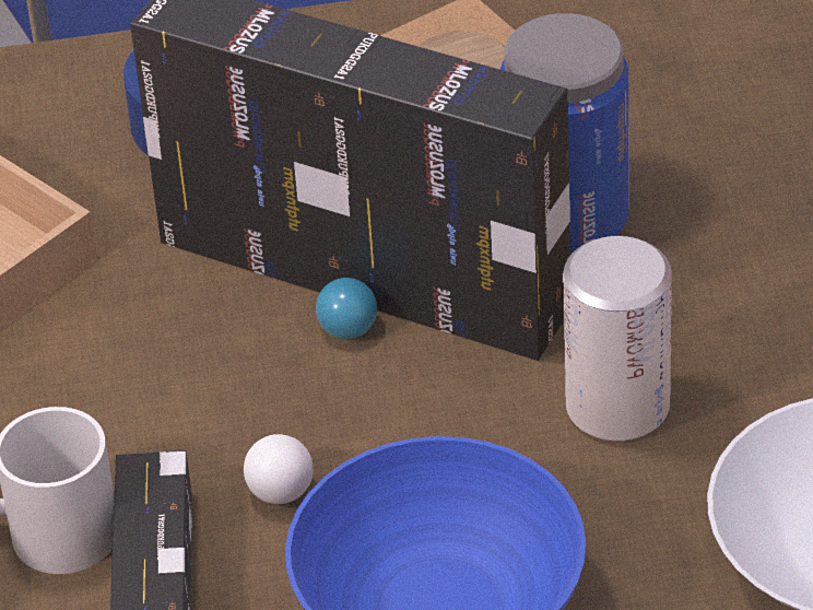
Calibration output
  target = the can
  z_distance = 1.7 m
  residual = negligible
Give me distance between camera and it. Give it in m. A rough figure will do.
1.7 m
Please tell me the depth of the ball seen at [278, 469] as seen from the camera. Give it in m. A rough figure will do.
About 1.7 m
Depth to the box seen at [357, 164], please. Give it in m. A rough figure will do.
About 1.8 m
